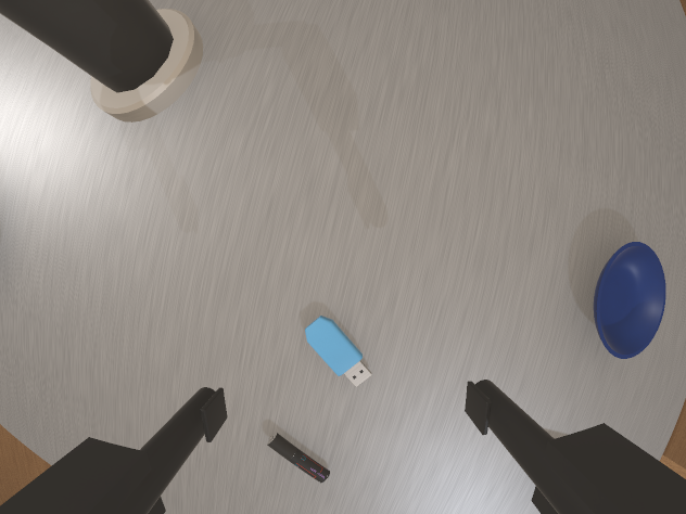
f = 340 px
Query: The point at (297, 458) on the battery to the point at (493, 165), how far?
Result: about 219 mm
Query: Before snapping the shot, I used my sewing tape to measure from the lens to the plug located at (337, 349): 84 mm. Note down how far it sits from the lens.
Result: 84 mm
